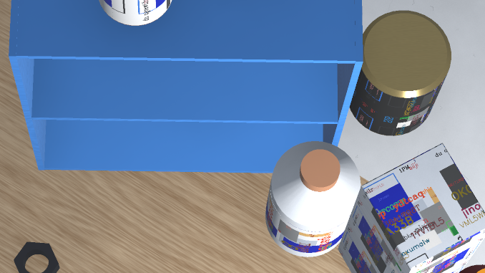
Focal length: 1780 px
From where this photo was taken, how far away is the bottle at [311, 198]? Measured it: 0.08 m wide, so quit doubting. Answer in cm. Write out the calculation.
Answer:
Actual size = 8.0 cm, as given
Opposite edges: (270, 183), (350, 213)
Apparent size = sqrt((350 - 270)^2 + (213 - 183)^2) = 85 px
Distance from the camera = focal length * actual size / apparent size = 1780 * 8.0 / 85 = 167.5 cm
